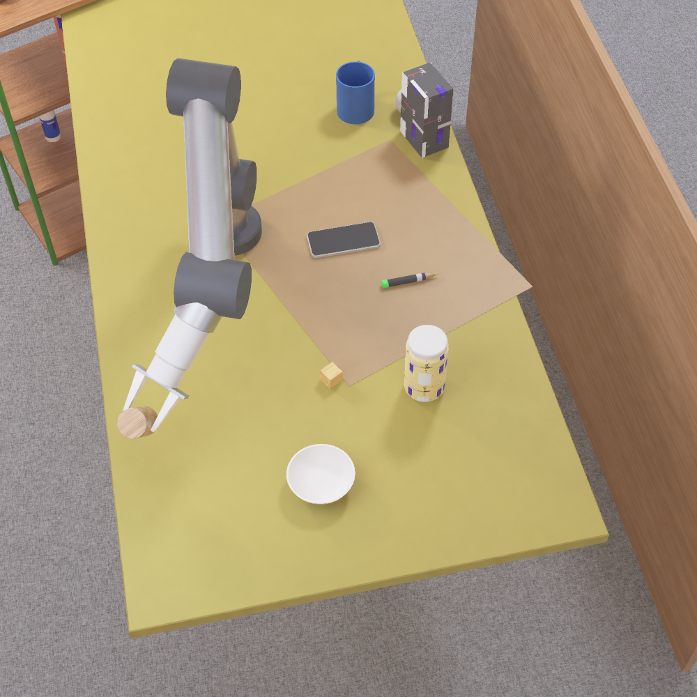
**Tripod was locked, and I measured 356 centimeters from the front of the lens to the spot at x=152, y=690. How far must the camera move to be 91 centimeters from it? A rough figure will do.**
That comes to 265 centimeters.

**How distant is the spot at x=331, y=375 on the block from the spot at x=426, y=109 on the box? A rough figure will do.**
Straight line: 85 centimeters.

